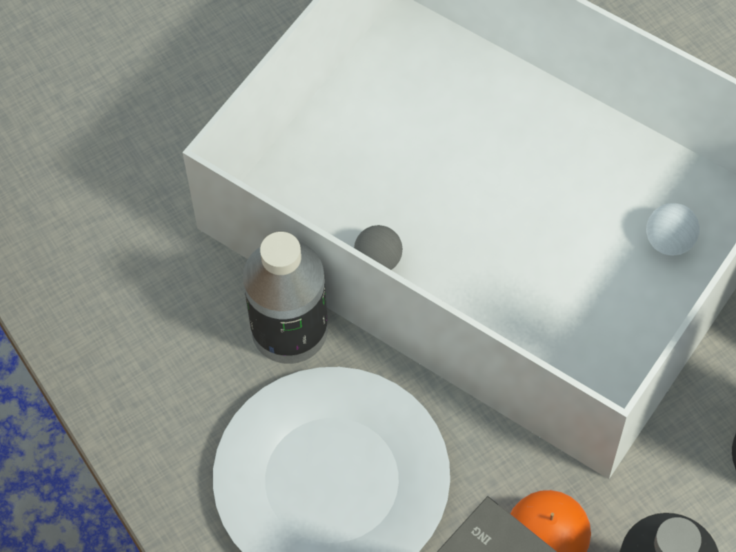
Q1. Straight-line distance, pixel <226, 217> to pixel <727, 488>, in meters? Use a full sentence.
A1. The 3D distance between pixel <226, 217> and pixel <727, 488> comes to 0.45 m.

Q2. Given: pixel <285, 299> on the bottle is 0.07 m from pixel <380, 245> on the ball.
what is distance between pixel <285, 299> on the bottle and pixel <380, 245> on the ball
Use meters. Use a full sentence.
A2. Going straight from pixel <285, 299> on the bottle to pixel <380, 245> on the ball covers 0.07 m.

